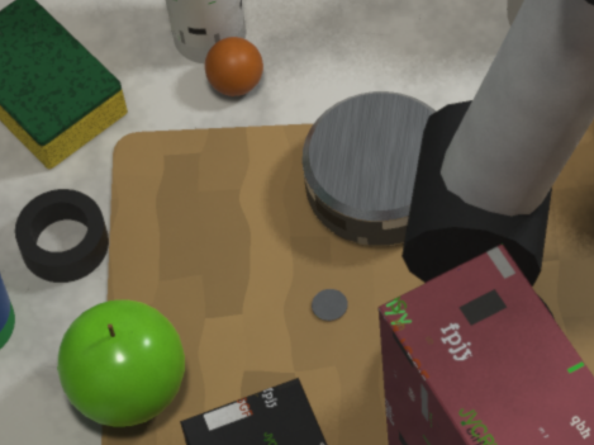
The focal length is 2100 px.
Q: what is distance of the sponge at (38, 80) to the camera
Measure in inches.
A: 47.1 in or so.
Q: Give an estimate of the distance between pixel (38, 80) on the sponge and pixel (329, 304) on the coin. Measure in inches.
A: Approximately 8.5 in.
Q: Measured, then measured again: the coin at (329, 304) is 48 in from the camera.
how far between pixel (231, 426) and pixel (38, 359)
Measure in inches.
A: Straight line: 6.8 in.
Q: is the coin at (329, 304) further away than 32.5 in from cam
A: yes
